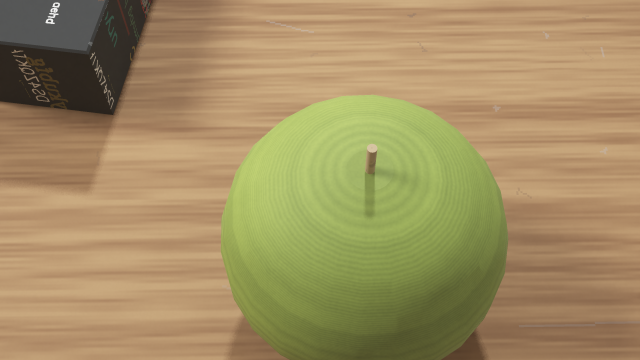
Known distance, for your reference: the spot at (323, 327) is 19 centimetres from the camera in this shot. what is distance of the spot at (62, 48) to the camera Approx. 25.9 centimetres.
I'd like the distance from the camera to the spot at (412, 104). Approx. 21.7 centimetres.
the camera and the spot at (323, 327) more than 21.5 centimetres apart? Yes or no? No.
